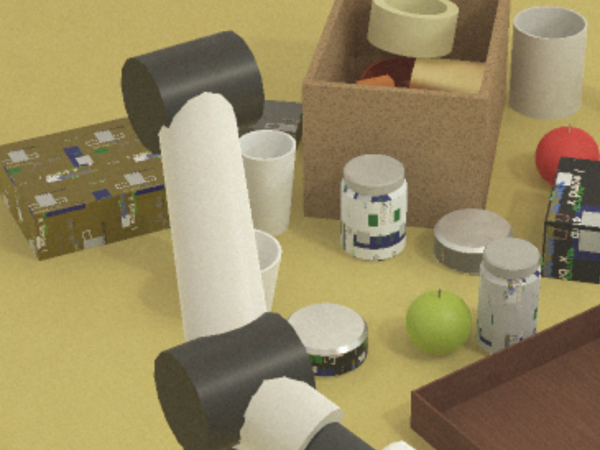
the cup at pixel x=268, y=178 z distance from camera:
1.88 m
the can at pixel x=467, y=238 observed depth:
1.86 m
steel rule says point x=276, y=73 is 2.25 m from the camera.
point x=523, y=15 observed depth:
2.15 m
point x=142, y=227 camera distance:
1.93 m
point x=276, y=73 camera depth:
2.25 m
